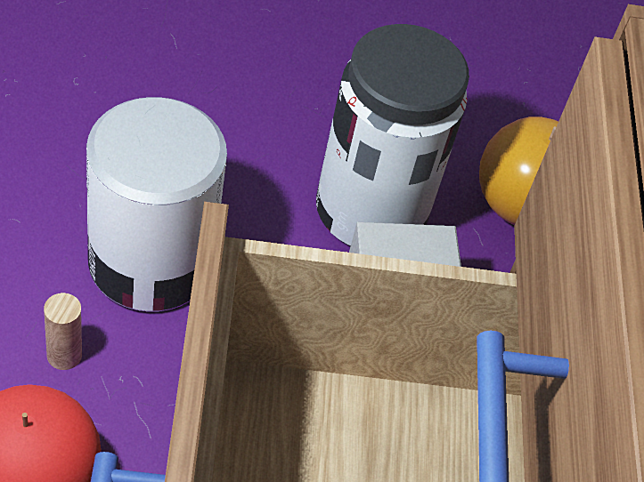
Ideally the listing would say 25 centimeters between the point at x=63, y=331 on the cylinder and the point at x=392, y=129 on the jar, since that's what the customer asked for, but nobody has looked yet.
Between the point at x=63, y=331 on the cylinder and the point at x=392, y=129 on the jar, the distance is 20.8 centimeters.
